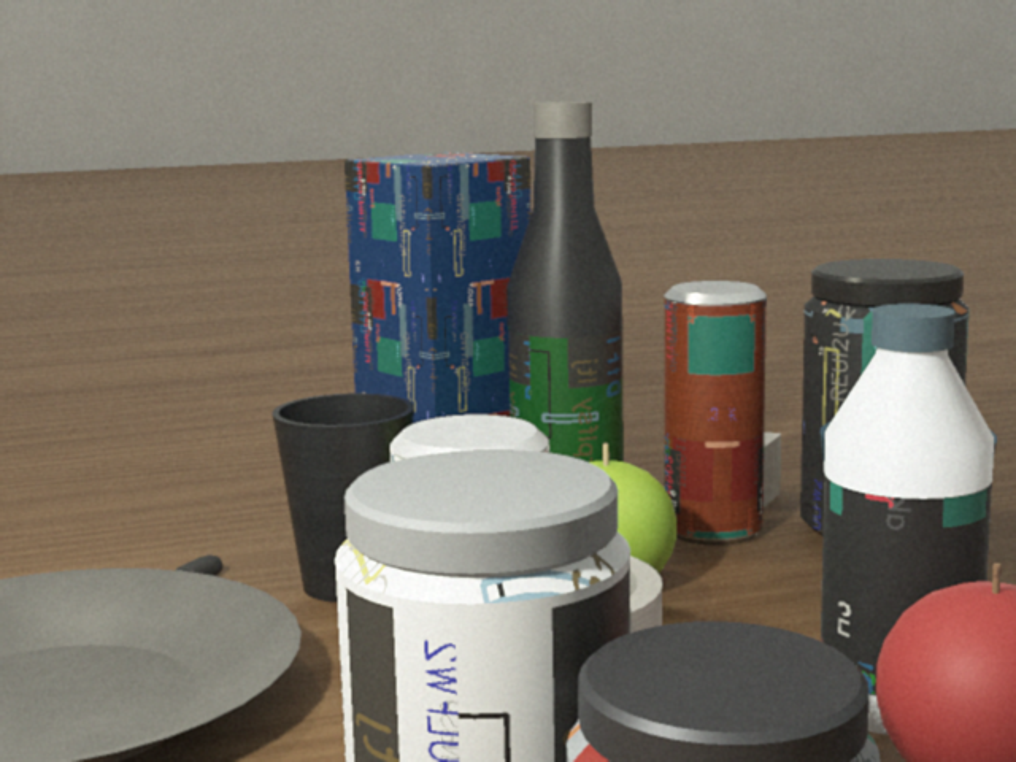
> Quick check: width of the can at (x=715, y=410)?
Approximately 0.052 m
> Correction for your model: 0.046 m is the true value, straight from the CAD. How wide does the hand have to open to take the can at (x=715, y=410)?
0.046 m
